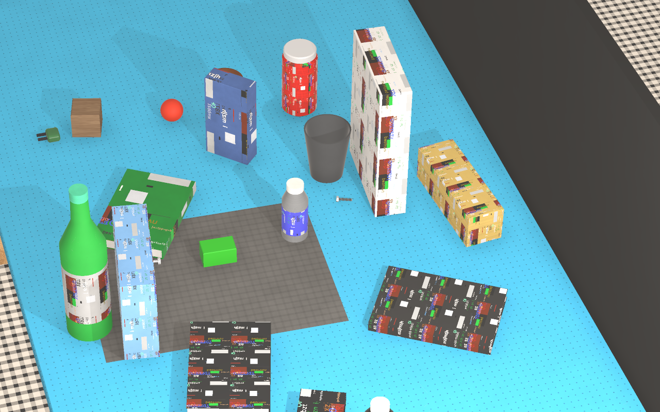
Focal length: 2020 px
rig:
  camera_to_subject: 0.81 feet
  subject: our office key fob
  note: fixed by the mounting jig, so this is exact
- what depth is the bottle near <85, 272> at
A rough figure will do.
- around 11 feet
